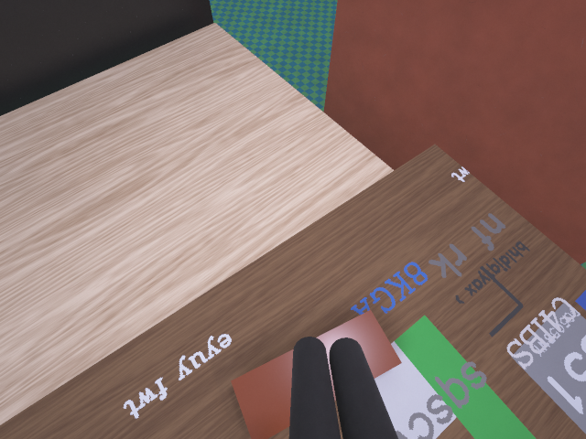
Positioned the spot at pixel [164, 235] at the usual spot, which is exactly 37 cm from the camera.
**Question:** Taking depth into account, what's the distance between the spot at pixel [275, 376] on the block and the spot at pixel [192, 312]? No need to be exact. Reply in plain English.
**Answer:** 11 cm

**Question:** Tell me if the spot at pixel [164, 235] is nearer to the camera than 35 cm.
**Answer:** no

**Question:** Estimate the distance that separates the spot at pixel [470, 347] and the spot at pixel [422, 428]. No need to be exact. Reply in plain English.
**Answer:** It comes to 9 cm.

